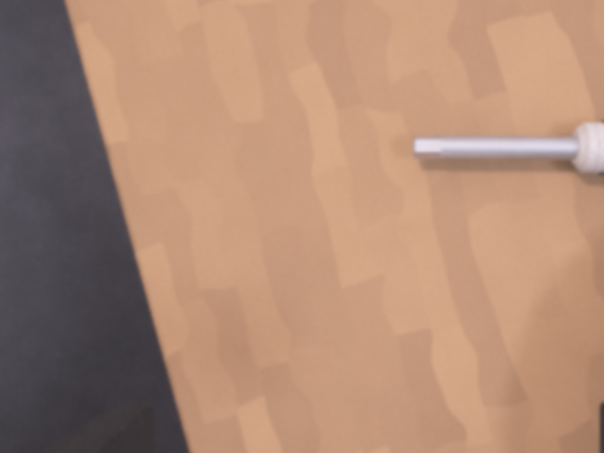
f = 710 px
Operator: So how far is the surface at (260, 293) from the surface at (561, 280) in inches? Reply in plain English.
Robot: Measured in 3D, the distance from the surface at (260, 293) to the surface at (561, 280) is 4.7 inches.
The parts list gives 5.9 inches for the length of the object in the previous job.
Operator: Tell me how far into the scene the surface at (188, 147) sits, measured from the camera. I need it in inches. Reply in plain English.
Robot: Relative to the camera, the surface at (188, 147) sits at a depth of 11.3 inches.
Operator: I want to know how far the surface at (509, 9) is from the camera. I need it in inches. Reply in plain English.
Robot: The surface at (509, 9) has a depth from the camera of 10.8 inches.
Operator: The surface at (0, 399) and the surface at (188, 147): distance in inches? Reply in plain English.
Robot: In the real scene, the surface at (0, 399) and the surface at (188, 147) are separated by 42.4 inches, point to point.
